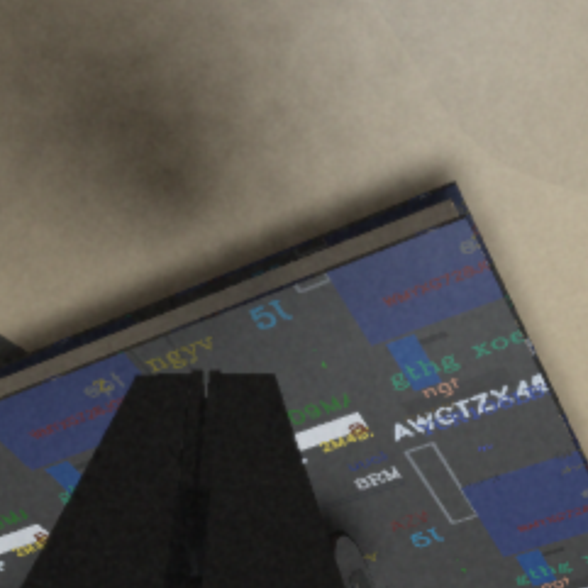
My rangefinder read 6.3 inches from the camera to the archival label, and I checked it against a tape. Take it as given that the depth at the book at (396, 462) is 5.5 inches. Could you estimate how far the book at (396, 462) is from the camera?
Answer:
It's 5.5 inches, as stated.
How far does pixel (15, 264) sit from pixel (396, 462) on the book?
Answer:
2.5 inches
